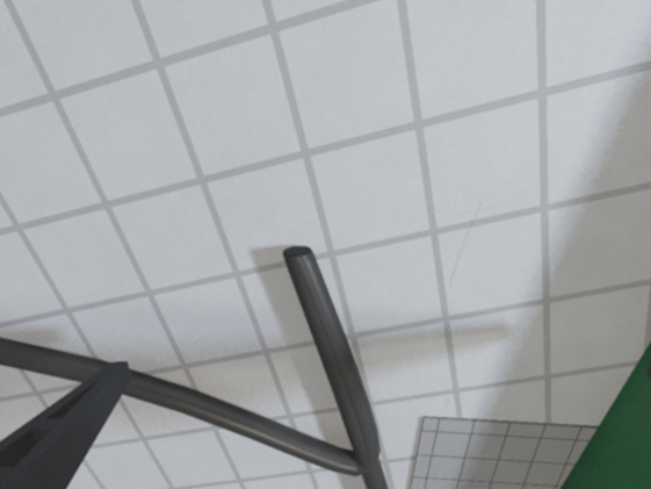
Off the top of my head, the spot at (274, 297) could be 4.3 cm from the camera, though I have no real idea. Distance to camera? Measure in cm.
Depth: 9.1 cm.
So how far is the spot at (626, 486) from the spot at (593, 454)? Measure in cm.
It comes to 1.1 cm.
